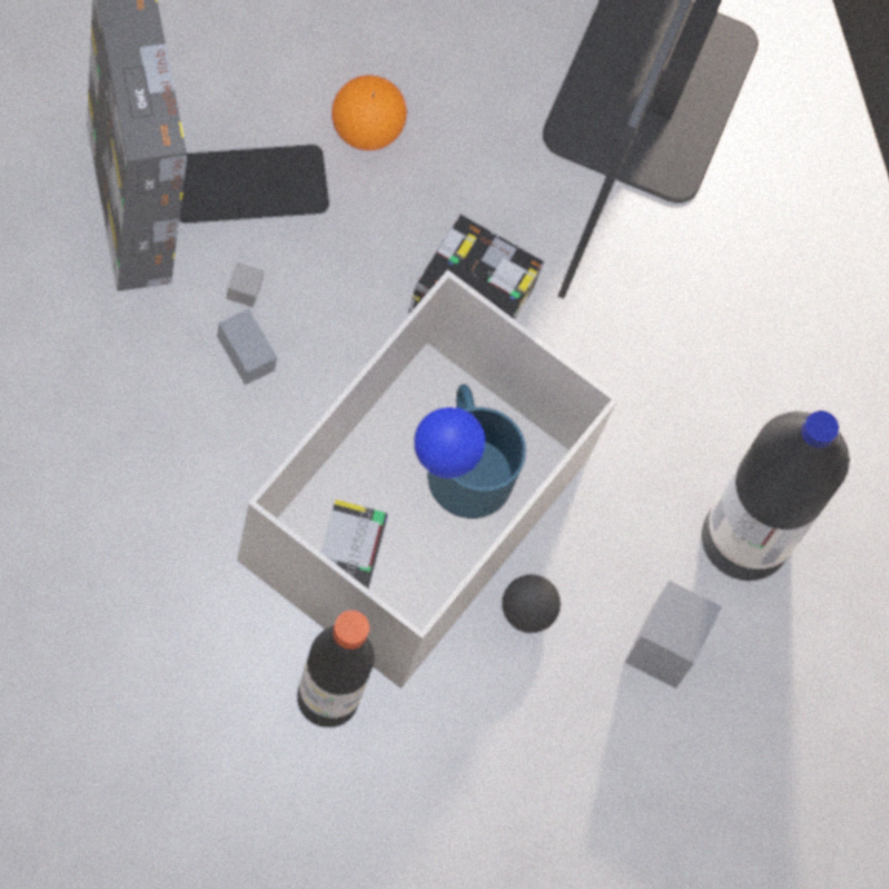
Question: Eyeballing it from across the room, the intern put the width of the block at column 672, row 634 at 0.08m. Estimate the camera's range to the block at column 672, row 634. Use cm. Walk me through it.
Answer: True size ≈ 5.5 cm
Edge pixels: (646, 621), (700, 648)
Apparent size = √((700 − 646)² + (648 − 621)²) = 60 px
Focal length ≈ 3160 px
Depth = focal length × true size ÷ apparent size = 3160 × 5.5 ÷ 60 = 289.7 cm
